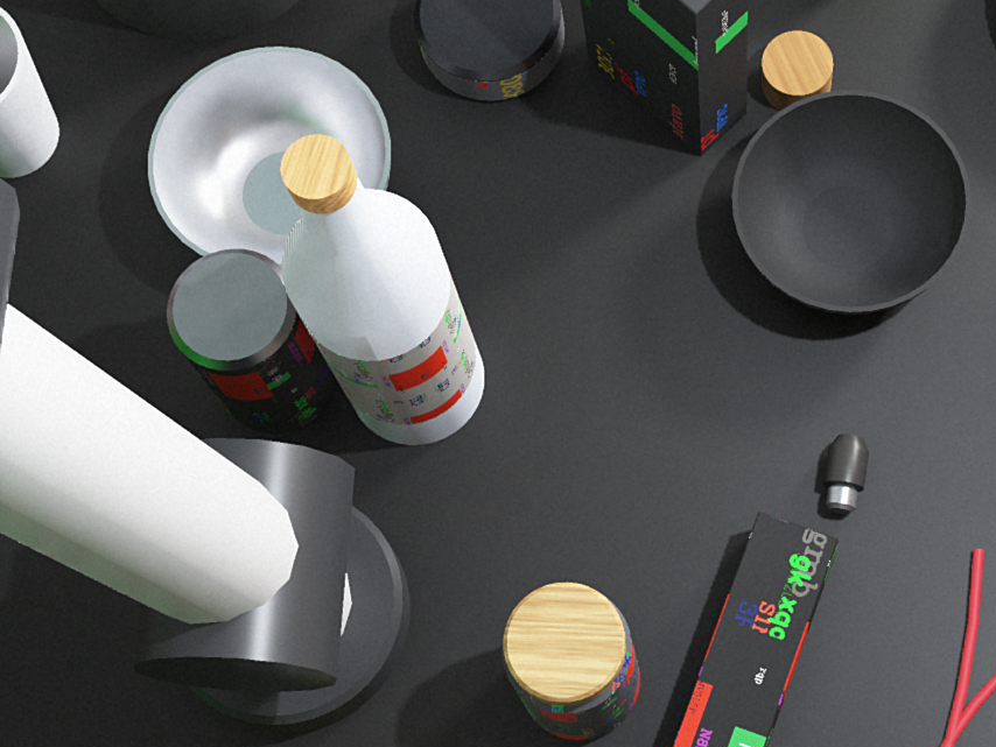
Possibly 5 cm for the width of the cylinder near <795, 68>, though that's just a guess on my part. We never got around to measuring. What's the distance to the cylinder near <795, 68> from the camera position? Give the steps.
Actual size: about 4.3 cm
Opposite edges: (762, 79), (830, 53)
Apparent size = sqrt((830 - 762)^2 + (79 - 53)^2) = 73 px
Focal length: about 2150 px
Depth = focal length * actual size / apparent size = 2150 * 4.3 / 73 = 126.6 cm
